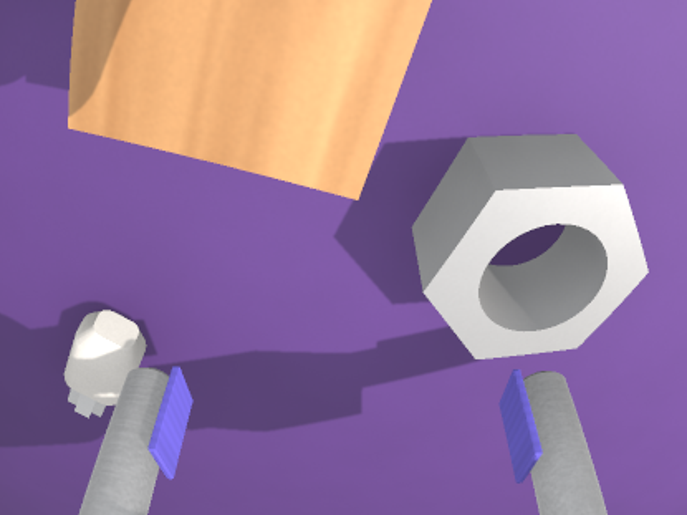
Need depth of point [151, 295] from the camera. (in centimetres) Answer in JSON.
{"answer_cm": 11.1}

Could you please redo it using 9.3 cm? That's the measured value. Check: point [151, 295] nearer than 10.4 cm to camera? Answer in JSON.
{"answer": true}

